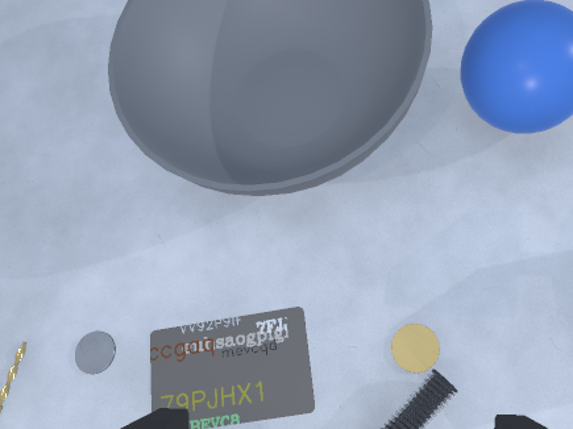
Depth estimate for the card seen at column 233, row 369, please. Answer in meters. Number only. 0.291
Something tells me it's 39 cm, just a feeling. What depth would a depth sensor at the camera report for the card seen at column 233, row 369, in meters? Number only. 0.291
